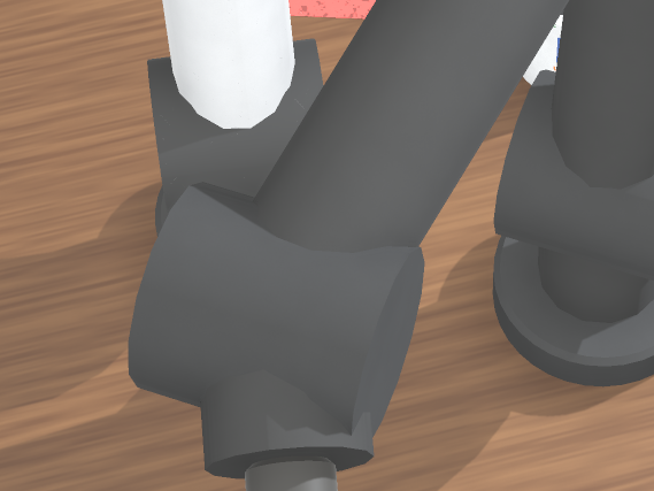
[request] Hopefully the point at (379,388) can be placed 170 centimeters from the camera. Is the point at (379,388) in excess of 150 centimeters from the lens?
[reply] No.
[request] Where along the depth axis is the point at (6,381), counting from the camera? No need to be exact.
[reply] 168 centimeters.
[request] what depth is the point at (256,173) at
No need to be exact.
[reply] 157 centimeters.
